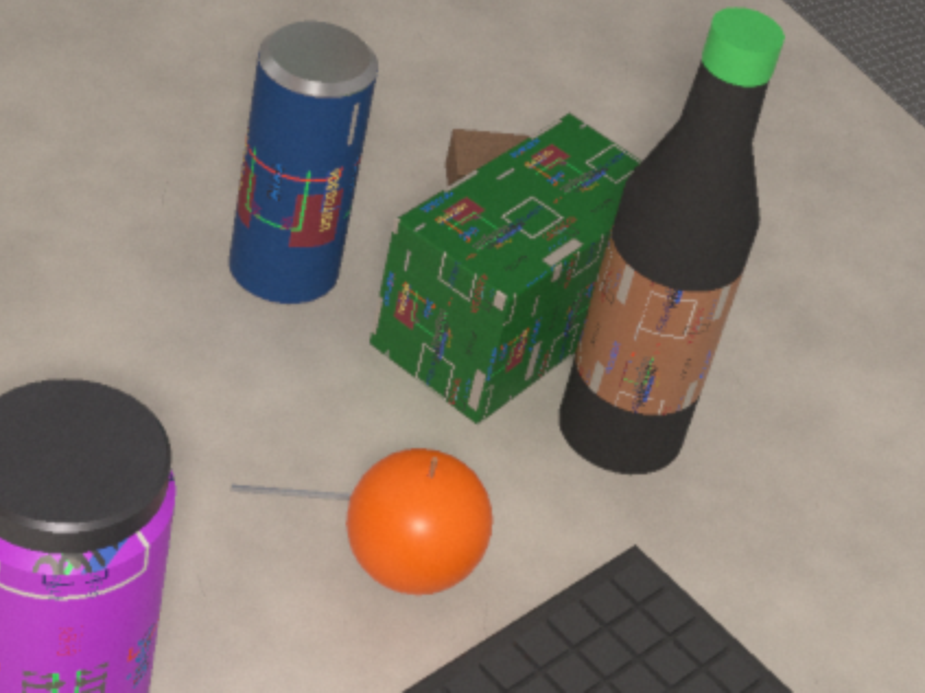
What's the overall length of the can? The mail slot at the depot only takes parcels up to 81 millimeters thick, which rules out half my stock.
It's 139 millimeters long.
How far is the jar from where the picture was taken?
Somewhere near 688 millimeters.
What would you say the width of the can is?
Probably around 51 millimeters.
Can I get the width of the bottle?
Around 57 millimeters across.
